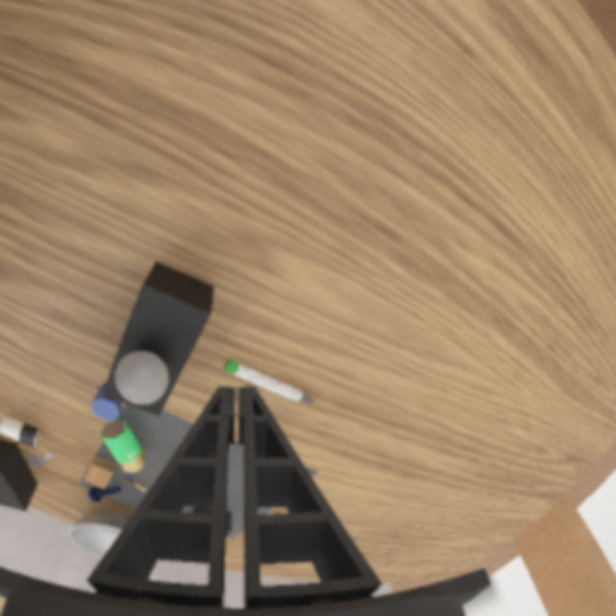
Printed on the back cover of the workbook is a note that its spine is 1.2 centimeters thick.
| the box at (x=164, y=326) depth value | 27.6 centimeters. |
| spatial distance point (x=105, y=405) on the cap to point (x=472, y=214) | 41.7 centimeters. |
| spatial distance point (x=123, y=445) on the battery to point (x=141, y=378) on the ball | 17.1 centimeters. |
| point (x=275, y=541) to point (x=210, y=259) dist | 26 centimeters. |
